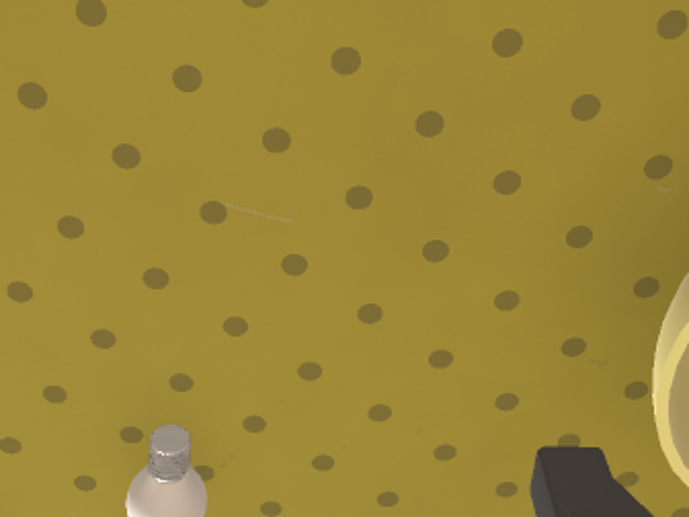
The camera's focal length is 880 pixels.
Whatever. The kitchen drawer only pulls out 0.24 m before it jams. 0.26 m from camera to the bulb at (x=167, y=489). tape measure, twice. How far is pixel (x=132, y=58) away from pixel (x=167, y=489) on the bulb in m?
0.127
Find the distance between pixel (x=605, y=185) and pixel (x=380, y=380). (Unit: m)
0.086
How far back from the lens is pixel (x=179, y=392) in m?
0.264
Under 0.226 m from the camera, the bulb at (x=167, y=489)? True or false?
False
